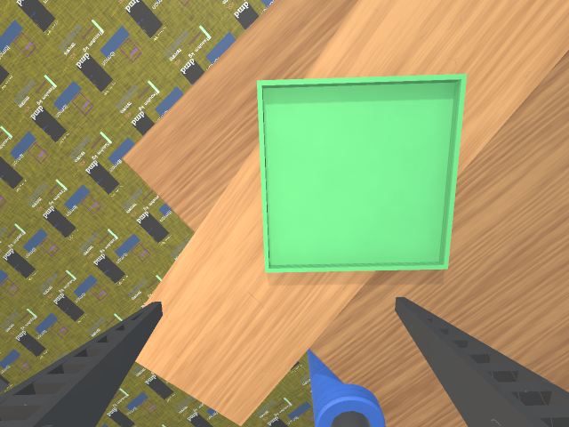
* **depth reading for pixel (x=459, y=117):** 0.271 m
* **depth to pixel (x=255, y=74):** 0.279 m
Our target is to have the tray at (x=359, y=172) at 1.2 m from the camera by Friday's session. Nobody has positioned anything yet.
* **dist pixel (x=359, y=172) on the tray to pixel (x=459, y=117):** 0.111 m
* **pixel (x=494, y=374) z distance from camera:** 0.064 m
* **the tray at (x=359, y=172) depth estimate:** 0.293 m
